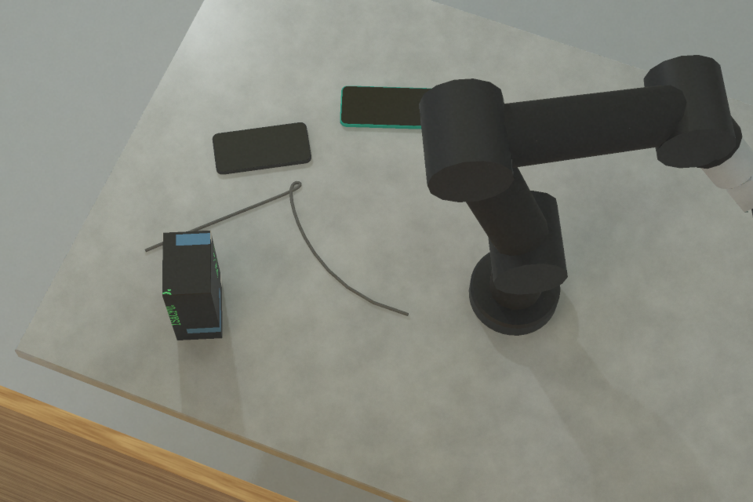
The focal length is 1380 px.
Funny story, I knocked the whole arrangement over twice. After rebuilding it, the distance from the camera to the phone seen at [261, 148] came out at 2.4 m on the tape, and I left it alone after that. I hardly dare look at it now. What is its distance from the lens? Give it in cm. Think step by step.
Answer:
Depth = 240.0 cm, as given
So the depth is 240.0 cm.
